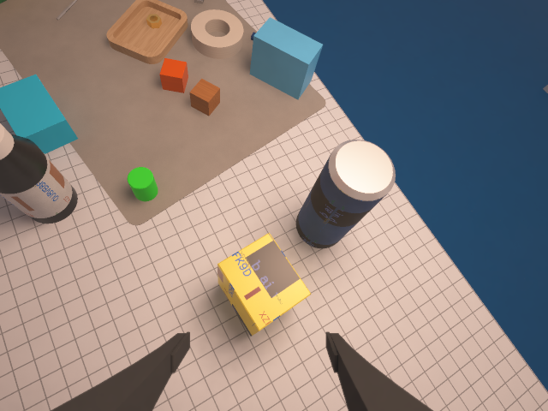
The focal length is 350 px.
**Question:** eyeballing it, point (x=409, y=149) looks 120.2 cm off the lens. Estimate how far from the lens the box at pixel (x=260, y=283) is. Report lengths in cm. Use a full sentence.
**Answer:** The camera sees the box at pixel (x=260, y=283) at a depth of 27.3 centimetres.

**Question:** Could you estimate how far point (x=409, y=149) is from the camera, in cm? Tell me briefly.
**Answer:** Measured from the camera, point (x=409, y=149) is 145.7 centimetres away.

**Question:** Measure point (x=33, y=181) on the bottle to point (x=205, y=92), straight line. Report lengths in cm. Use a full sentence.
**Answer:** The 3D distance between point (x=33, y=181) on the bottle and point (x=205, y=92) comes to 20 centimetres.

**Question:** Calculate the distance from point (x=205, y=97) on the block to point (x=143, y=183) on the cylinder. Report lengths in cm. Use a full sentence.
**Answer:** The Euclidean distance from point (x=205, y=97) on the block to point (x=143, y=183) on the cylinder measures 12.8 centimetres.

